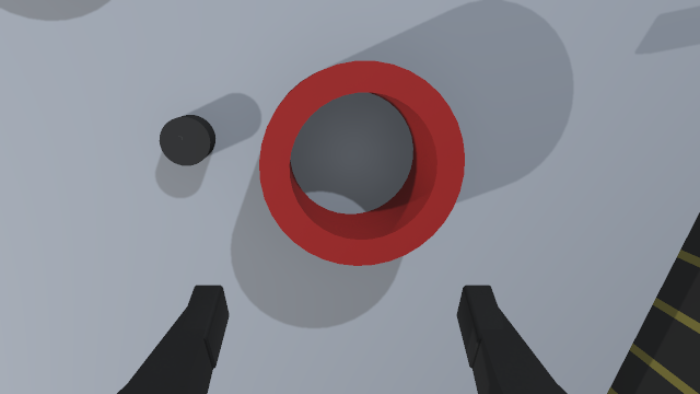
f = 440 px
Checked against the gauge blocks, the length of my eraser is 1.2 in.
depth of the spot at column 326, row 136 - 10.5 in
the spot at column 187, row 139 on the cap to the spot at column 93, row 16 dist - 3.2 in
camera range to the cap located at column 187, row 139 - 9.4 in
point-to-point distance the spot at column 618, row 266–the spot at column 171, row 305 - 12.1 in
